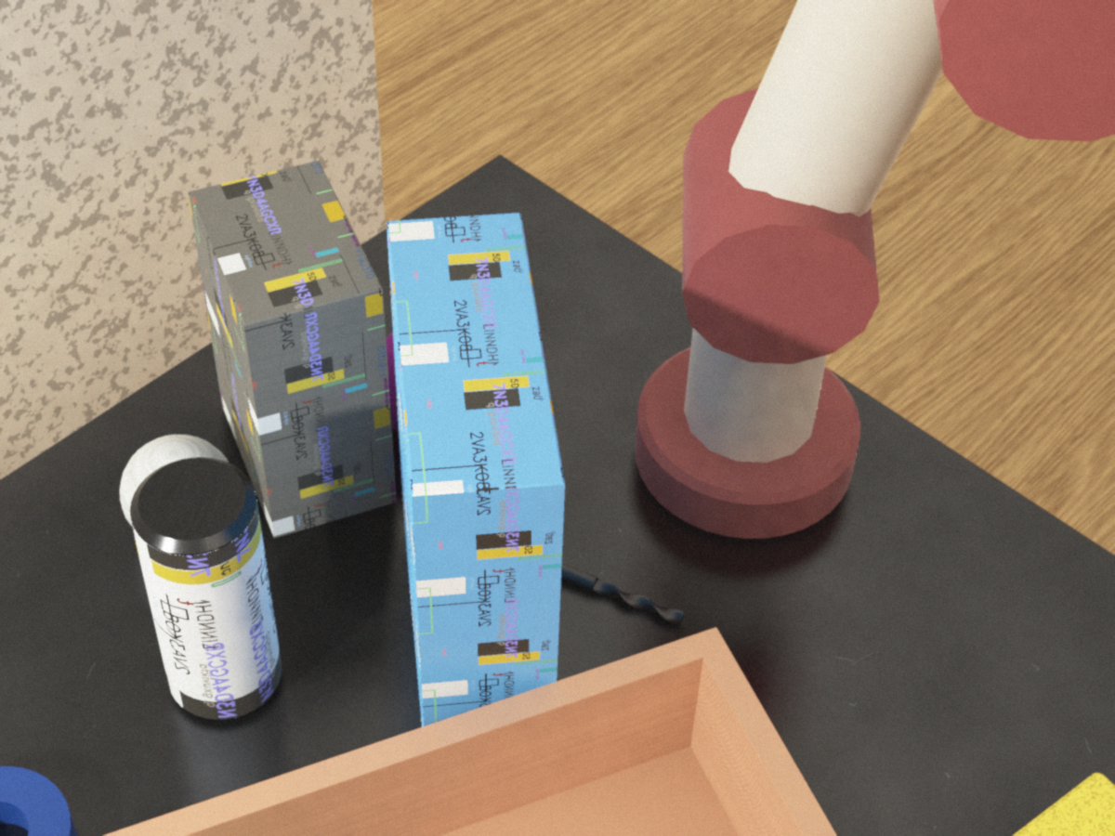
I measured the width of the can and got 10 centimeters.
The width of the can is 10 centimeters.
